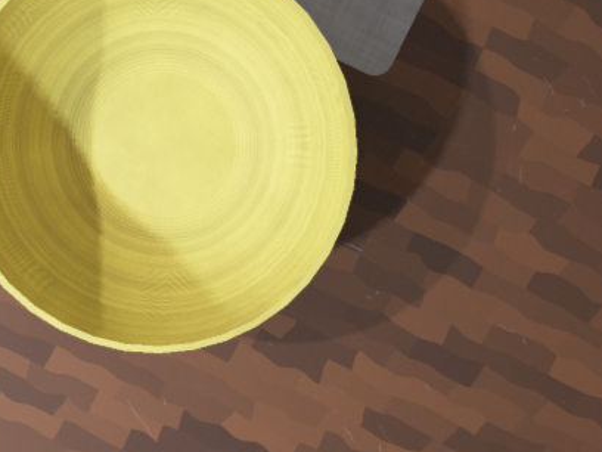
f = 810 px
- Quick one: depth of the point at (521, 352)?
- The depth of the point at (521, 352) is 42.1 centimetres.
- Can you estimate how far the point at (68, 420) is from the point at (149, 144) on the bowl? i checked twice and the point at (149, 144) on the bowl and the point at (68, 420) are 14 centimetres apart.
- The straight-line distance between the point at (149, 144) on the bowl and the point at (68, 420) is 14 centimetres.
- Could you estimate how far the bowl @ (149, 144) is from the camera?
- The depth of the bowl @ (149, 144) is 36 centimetres.
